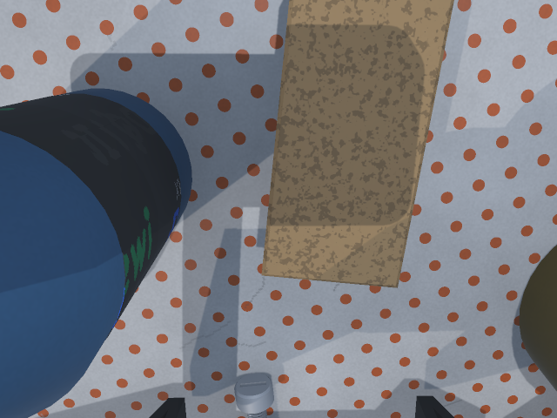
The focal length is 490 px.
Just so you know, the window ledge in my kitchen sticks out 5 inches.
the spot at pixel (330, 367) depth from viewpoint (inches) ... 6
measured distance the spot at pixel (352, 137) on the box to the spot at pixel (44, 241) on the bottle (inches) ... 2.3
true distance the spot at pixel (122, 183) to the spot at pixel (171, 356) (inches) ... 3.3
